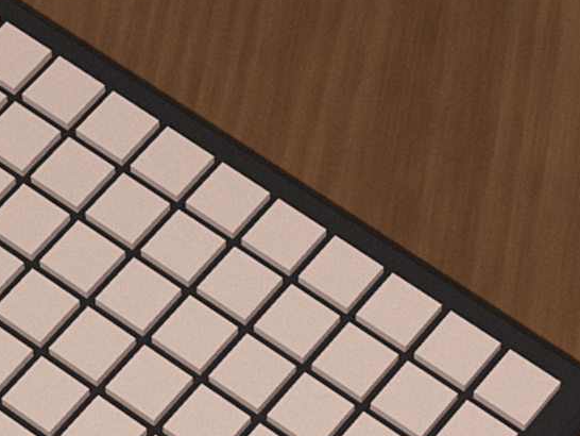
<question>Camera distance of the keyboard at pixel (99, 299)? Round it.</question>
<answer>89 centimetres</answer>
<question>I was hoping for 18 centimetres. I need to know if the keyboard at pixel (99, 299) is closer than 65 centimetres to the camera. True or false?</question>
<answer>false</answer>
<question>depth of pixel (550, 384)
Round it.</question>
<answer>88 centimetres</answer>
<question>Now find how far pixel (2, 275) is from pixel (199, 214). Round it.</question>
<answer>6 centimetres</answer>
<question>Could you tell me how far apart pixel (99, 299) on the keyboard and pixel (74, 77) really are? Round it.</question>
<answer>7 centimetres</answer>
